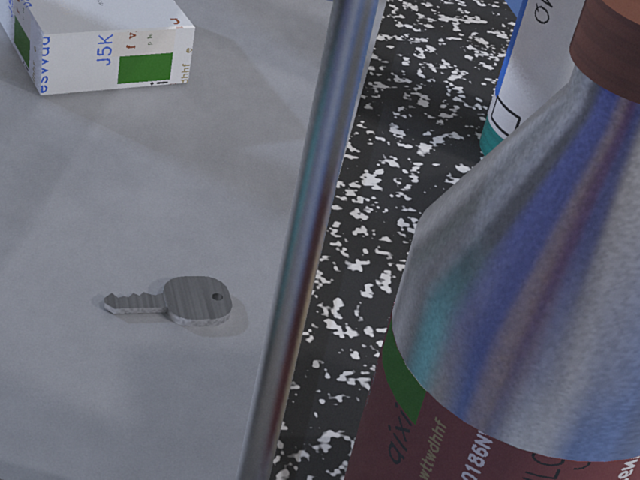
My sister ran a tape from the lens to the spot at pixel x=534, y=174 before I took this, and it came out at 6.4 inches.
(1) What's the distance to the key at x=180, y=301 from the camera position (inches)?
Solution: 12.3 inches from the camera.
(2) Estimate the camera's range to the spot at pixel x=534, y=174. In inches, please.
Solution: It's 6.4 inches away.
